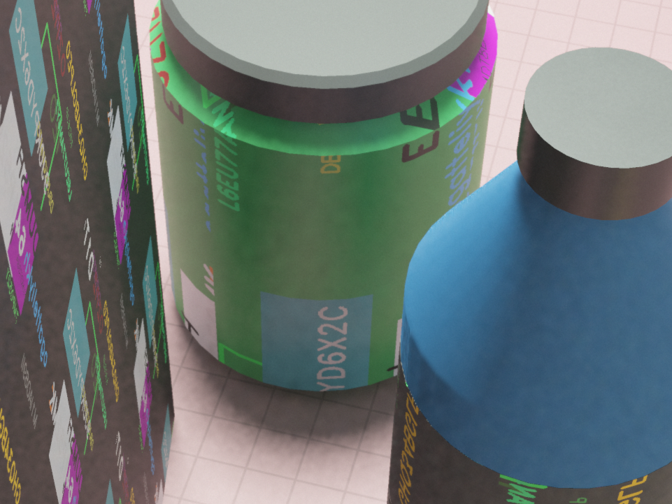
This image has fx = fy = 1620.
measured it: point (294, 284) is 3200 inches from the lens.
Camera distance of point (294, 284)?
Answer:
That 3200 inches doesn't fit this picture. I'd estimate 16.2 inches.
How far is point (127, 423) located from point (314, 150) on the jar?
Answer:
3 inches
